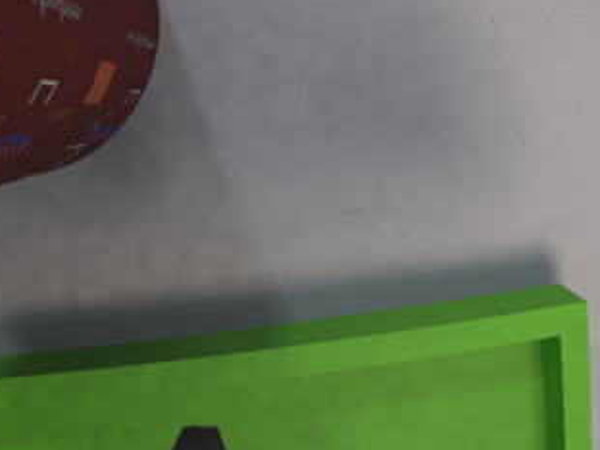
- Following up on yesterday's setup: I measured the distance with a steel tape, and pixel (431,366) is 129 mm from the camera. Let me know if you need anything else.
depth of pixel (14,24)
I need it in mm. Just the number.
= 57
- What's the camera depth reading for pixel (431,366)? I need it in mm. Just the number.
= 129
